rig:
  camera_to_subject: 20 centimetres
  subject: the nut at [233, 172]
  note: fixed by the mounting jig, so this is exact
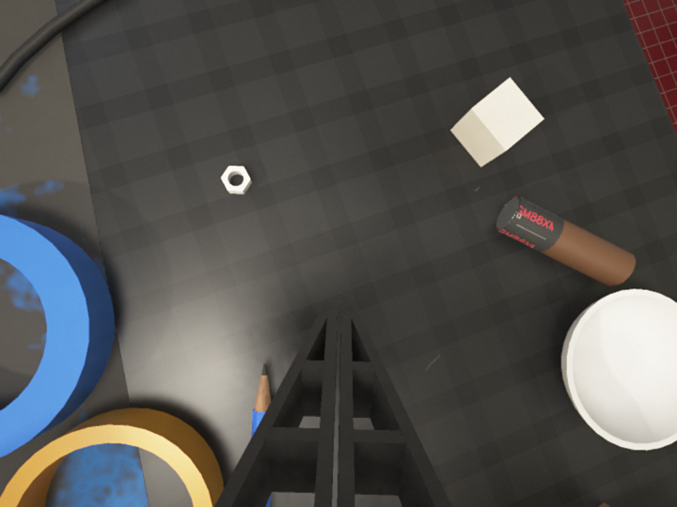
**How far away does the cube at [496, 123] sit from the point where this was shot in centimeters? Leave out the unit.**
19.3

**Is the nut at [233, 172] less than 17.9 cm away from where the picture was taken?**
No.

